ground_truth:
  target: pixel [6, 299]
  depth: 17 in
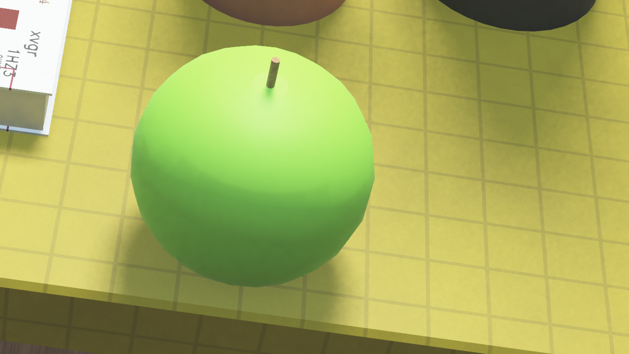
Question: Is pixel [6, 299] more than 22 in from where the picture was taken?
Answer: No

